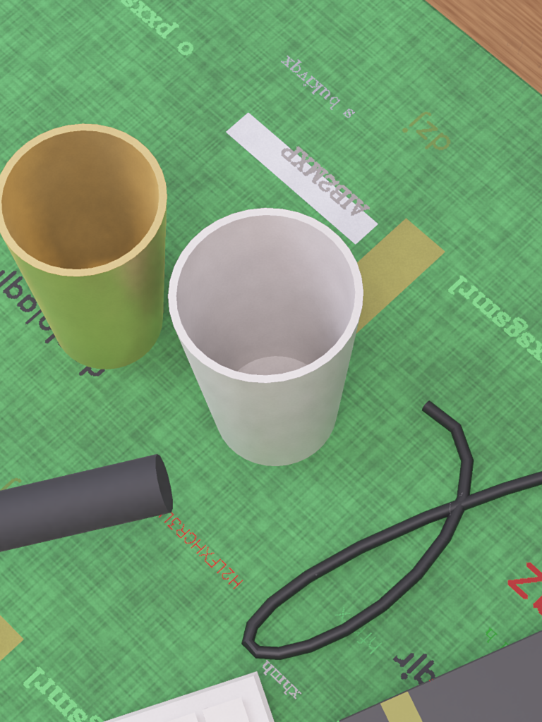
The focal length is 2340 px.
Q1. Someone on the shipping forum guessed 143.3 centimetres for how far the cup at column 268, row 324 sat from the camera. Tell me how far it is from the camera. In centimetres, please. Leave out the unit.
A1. 96.9

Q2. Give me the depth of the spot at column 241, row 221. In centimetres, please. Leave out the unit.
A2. 90.2

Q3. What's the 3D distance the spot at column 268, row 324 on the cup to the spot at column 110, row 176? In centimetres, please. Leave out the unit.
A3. 9

